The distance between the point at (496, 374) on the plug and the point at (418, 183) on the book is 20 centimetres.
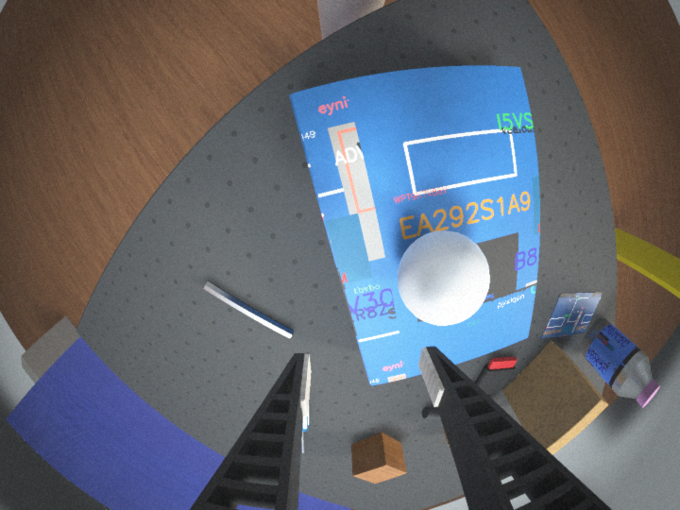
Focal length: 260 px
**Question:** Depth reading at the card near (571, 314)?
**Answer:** That's 19.2 centimetres.

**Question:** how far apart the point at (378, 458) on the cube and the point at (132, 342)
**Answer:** 27.7 centimetres

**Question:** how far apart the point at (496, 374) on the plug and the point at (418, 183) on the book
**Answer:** Straight line: 20 centimetres.

